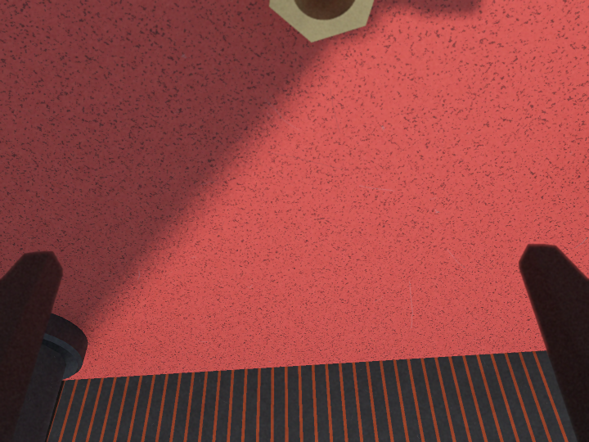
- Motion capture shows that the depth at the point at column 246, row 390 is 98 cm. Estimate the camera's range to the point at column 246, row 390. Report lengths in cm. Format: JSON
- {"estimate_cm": 98}
